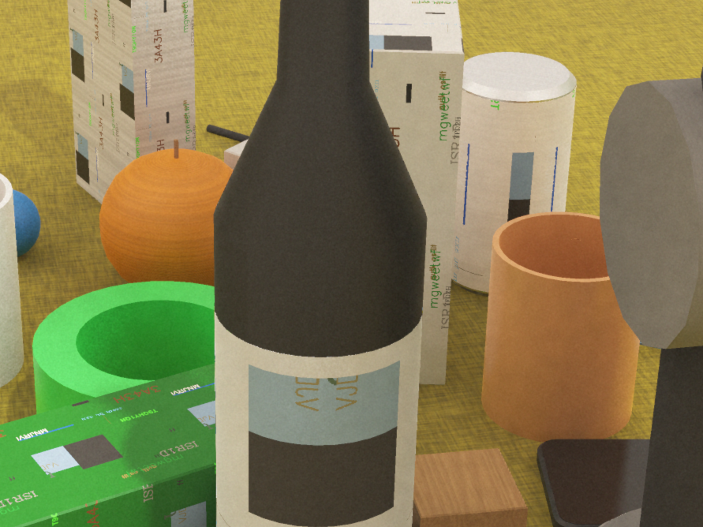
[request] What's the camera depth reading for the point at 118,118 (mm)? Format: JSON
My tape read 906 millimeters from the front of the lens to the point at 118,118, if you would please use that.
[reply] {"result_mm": 906}
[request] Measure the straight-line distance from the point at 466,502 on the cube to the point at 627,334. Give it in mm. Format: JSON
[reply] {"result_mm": 135}
